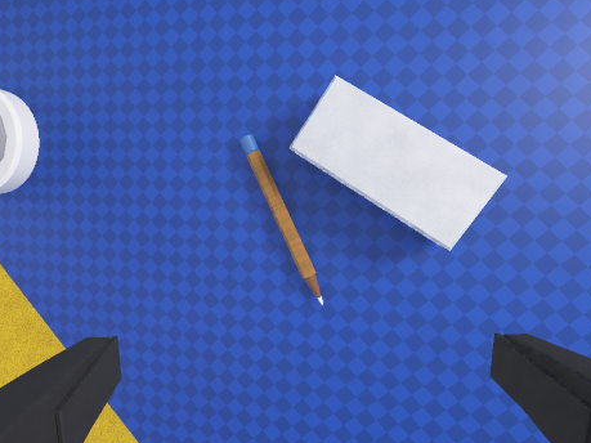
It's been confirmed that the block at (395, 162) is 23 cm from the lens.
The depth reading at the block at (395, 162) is 23 cm.
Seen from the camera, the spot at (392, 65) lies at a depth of 26 cm.
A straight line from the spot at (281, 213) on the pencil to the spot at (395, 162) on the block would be 8 cm long.
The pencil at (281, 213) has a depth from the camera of 27 cm.
